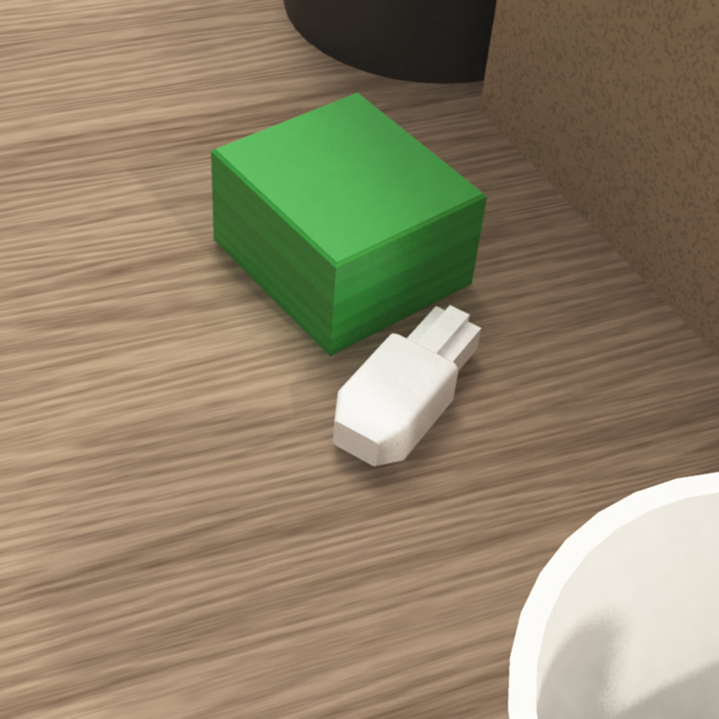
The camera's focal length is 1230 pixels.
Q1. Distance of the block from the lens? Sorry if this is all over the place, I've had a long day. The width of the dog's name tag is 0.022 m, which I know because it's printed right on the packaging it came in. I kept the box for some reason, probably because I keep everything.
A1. ~0.265 m.

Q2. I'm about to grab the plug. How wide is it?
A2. ~0.019 m.

